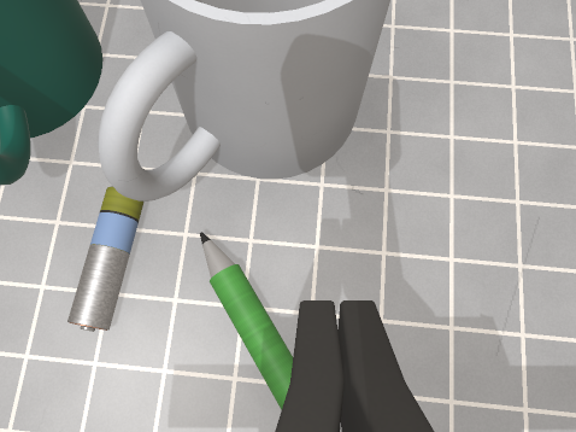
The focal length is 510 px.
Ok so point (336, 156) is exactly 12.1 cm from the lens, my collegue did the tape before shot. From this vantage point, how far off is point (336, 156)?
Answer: 12.1 cm.
